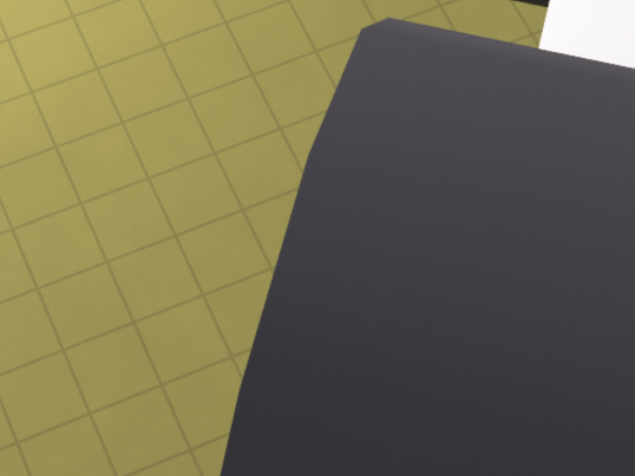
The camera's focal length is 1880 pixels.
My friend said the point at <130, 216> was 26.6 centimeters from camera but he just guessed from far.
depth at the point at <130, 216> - 50.7 centimeters
